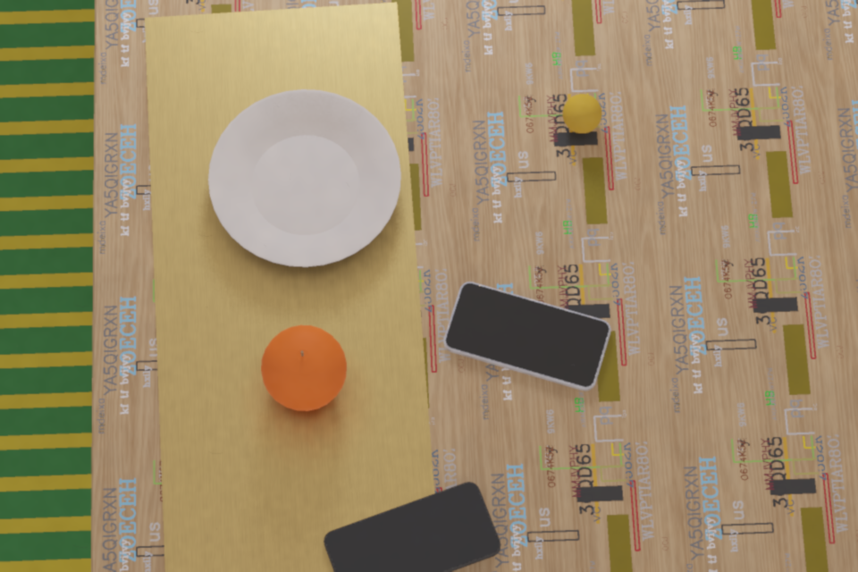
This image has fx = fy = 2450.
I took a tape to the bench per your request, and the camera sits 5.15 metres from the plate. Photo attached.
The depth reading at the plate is 5.15 metres.
